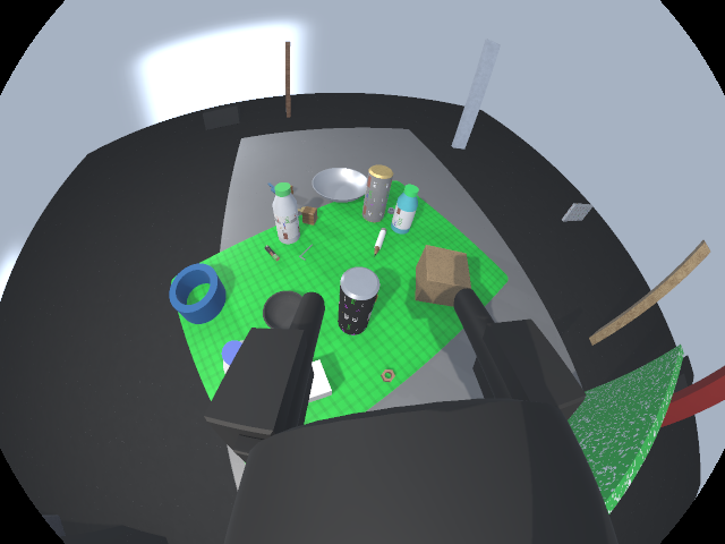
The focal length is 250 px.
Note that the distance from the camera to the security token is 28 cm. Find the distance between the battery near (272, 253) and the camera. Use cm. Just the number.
49
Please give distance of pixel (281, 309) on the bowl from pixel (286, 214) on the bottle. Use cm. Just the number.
18
